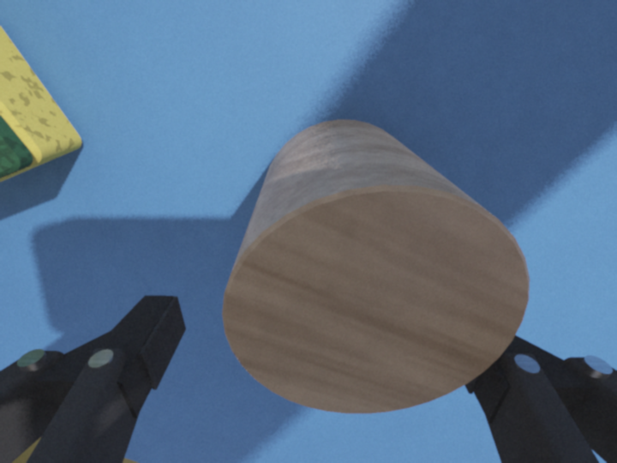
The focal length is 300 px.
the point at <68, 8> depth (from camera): 3.1 in
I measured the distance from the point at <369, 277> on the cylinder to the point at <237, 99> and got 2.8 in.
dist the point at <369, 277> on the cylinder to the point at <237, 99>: 2.8 in
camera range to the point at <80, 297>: 5 in
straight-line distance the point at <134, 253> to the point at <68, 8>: 3.1 in
